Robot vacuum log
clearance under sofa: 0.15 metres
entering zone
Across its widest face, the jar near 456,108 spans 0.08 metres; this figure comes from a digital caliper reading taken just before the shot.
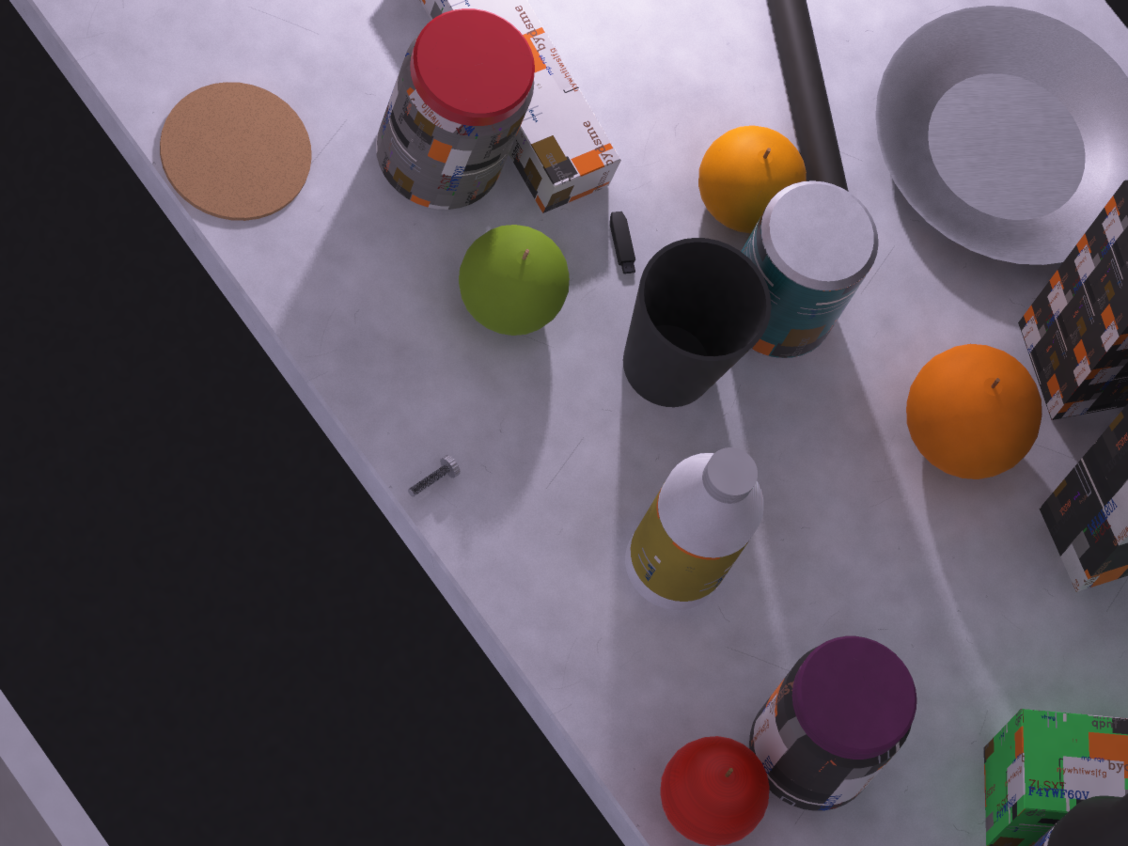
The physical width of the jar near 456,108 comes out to 0.08 metres.
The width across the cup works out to 0.08 metres.
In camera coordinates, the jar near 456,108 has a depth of 2.38 metres.
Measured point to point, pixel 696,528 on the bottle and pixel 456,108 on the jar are 0.3 metres apart.
